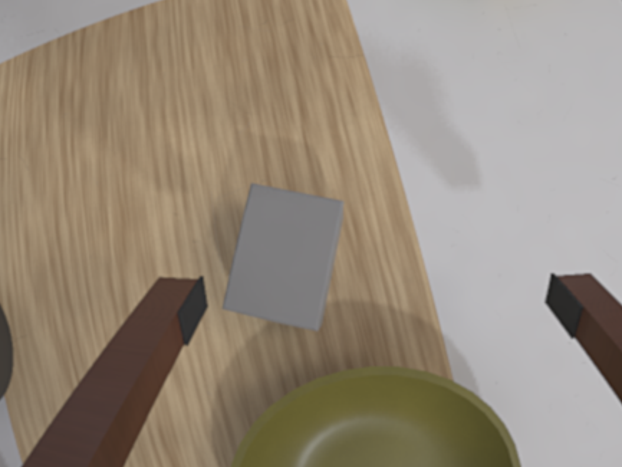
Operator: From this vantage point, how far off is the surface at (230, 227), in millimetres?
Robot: 175 millimetres.
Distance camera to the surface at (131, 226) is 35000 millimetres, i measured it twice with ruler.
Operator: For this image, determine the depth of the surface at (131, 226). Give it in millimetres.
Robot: About 178 millimetres, going by the photo. Is 35000 millimetres a typo?
